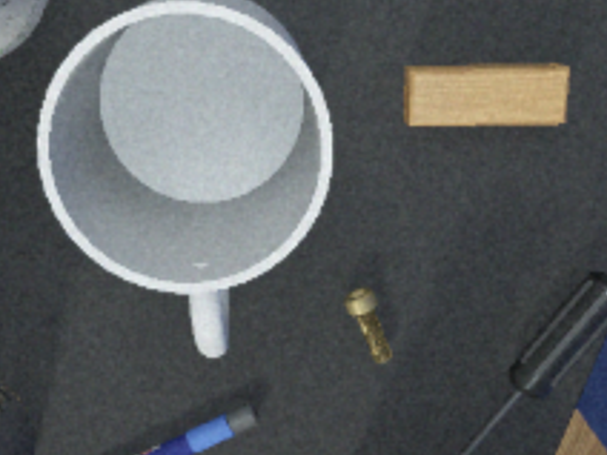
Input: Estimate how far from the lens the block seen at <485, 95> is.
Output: About 0.357 m.
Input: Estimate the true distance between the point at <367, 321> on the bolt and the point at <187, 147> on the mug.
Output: approx 0.099 m
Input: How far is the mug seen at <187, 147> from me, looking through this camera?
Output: I'd estimate 0.369 m.
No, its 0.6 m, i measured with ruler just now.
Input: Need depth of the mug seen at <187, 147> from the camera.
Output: The stated value is 0.6 m.
